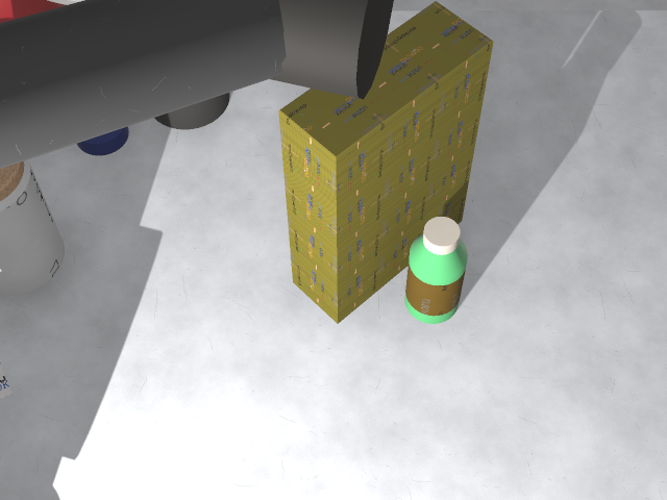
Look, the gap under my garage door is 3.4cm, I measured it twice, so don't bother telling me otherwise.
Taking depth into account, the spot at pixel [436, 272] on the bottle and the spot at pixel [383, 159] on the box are 13cm apart.
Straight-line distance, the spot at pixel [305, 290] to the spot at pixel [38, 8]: 45cm.
